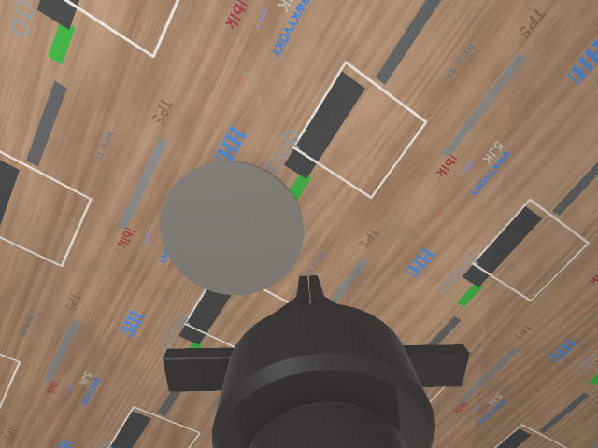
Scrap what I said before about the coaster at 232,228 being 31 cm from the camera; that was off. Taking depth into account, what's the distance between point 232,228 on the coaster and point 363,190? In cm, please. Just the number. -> 9.8
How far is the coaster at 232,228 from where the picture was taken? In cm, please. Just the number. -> 22.1
